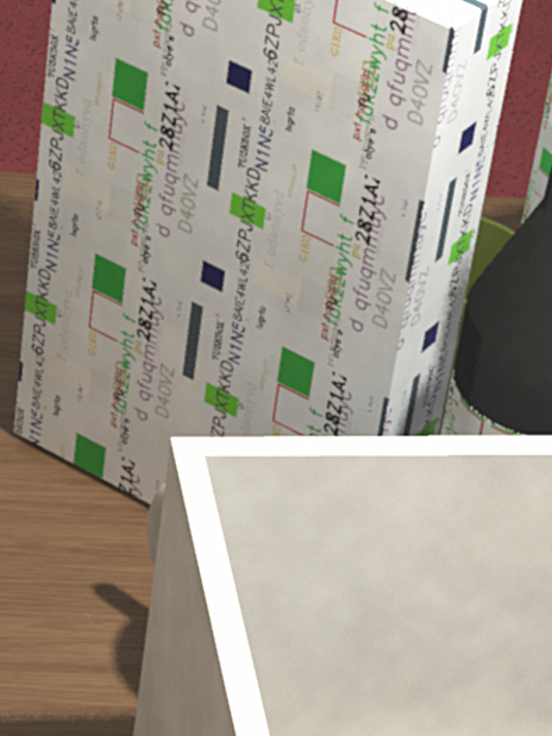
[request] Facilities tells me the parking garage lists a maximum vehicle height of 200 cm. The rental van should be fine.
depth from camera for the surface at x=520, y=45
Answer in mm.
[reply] 3336 millimetres
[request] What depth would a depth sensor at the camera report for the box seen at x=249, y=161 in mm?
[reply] 1334 millimetres
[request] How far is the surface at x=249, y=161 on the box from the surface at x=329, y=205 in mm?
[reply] 41 millimetres
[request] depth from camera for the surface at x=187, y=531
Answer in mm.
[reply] 1189 millimetres
